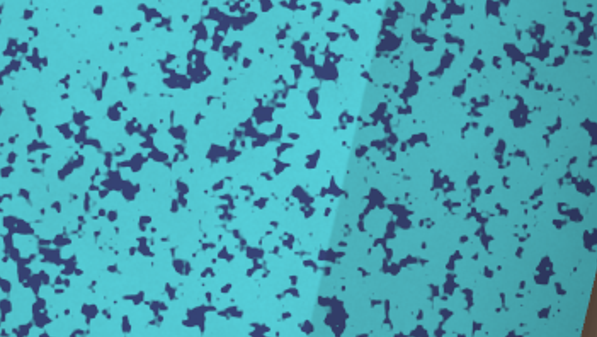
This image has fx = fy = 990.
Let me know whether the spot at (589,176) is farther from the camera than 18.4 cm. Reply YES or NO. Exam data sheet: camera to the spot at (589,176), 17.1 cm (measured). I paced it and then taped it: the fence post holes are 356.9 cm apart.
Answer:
NO
